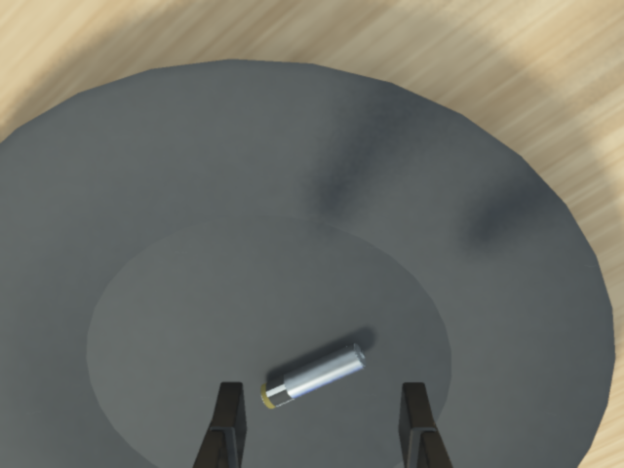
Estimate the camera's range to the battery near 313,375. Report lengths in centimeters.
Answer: Approximately 20.7 centimeters.
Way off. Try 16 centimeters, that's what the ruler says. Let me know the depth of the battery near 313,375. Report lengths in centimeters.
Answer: 16 centimeters.
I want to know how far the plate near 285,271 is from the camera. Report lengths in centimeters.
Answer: Approximately 15.2 centimeters.
